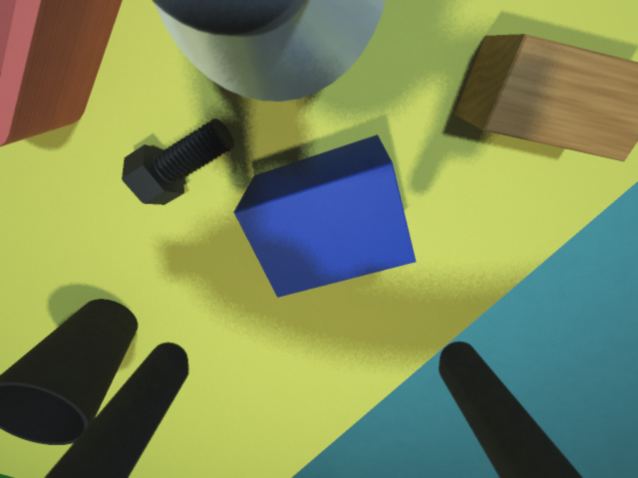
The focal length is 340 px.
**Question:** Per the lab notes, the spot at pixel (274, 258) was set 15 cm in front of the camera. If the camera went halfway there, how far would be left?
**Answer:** 7.5 cm

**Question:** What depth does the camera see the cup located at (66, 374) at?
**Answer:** 17.2 cm

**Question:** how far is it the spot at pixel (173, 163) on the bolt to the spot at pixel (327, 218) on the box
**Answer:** 7.7 cm

